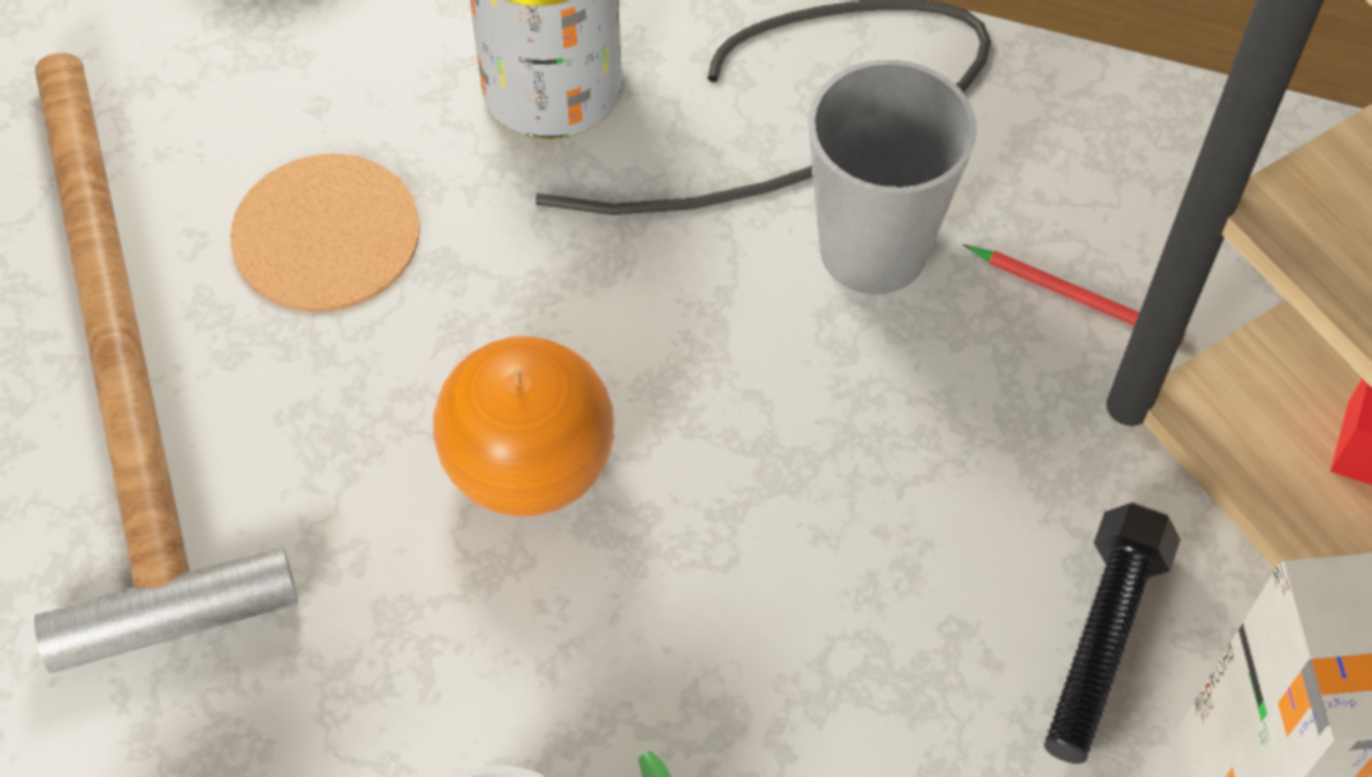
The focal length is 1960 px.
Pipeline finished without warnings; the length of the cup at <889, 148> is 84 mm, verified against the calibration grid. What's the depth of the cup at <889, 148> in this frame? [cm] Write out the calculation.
Actual size ≈ 8.4 cm (from the question)
Edges: (893, 60), (893, 290)
Size in the image = 290 - 60 = 230 px
Distance = focal length · actual size / size in the image = 1960 · 8.4 / 230 = 71.6 cm
